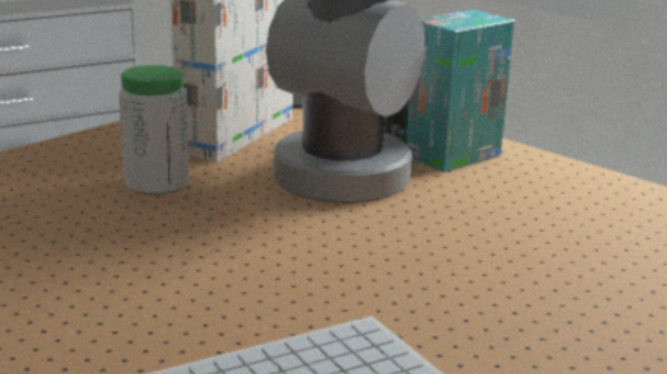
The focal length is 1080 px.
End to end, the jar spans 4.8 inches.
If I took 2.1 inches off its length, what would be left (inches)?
2.7
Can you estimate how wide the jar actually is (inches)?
2.4
